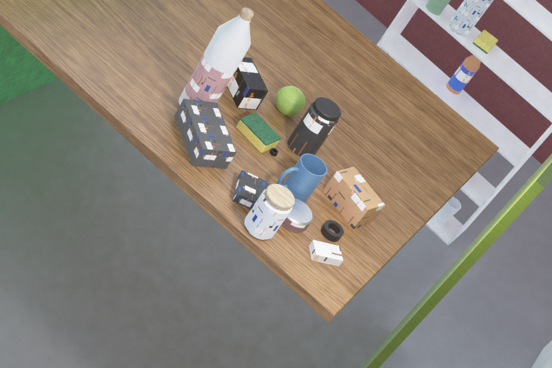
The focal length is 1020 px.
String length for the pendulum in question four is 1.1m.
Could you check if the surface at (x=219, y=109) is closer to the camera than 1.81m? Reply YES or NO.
NO.

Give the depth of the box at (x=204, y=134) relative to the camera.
About 2.41m.

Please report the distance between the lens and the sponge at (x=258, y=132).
About 2.56m.

